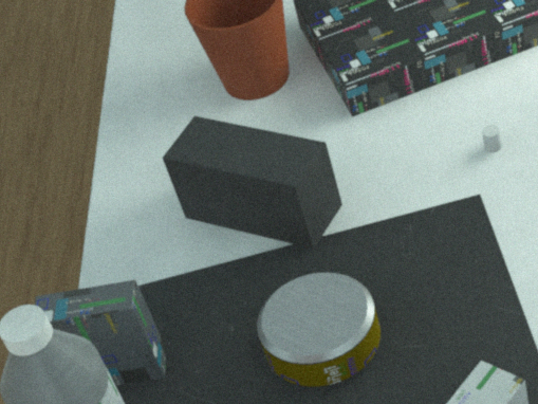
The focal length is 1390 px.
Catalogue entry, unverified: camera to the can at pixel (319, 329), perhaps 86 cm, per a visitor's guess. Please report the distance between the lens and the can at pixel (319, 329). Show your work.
Actual span ≈ 8.2 cm
Edges: (262, 346), (375, 313)
Span in pixels = √((375 − 262)² + (346 − 313)²) = 118 px
Distance = focal length × actual span ÷ span in pixels = 1390 × 8.2 ÷ 118 = 96.6 cm
